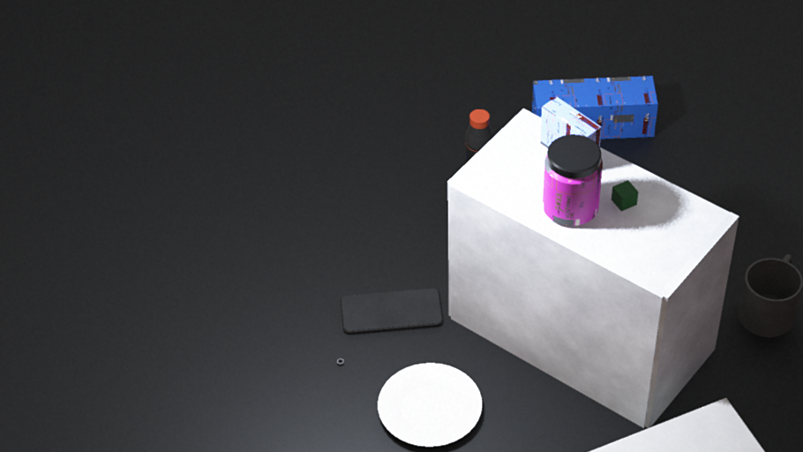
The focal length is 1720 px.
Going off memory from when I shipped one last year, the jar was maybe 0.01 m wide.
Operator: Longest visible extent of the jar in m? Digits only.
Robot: 0.12
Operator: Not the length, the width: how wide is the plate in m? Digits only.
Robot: 0.15
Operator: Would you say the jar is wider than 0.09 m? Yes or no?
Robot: no
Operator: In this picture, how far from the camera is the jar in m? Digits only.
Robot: 2.21
